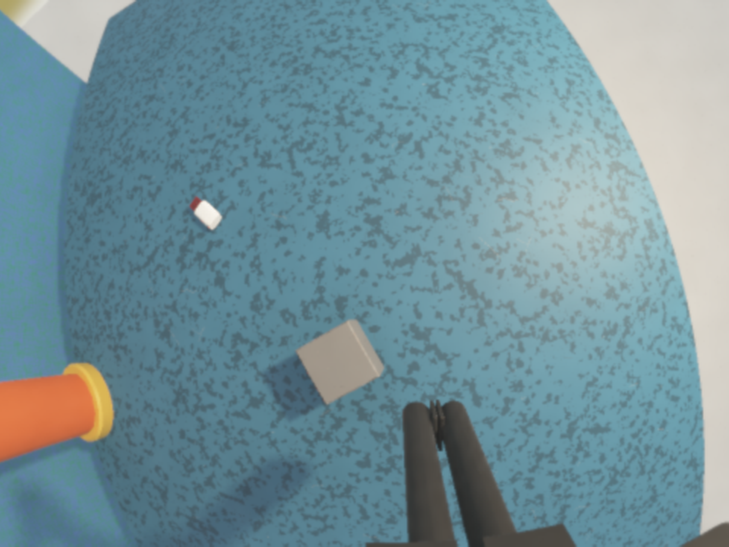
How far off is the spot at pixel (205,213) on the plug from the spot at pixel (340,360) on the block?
0.186 meters.
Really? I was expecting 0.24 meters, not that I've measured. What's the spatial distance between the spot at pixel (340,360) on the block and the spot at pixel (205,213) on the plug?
0.186 meters.
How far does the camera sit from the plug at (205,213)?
0.296 meters.
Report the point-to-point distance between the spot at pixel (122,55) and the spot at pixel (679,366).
0.826 meters.
